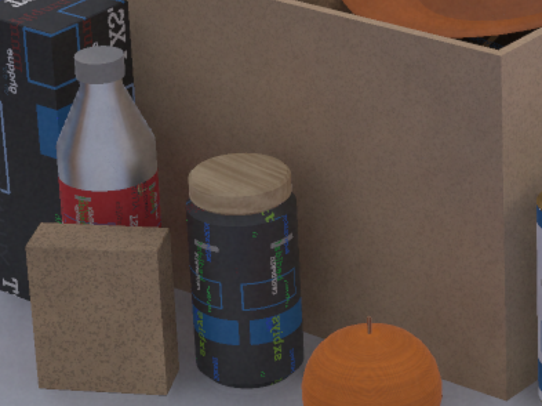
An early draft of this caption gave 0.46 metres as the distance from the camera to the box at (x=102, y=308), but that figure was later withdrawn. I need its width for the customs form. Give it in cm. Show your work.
Depth ≈ 162.8 cm
Endpoints: (31, 314), (175, 304)
Apparent span = √((175 - 31)² + (314 - 304)²) = 144 px
Focal length ≈ 2710 px
Actual span = depth × apparent span / focal length = 162.8 × 144 / 2710 = 8.7 cm
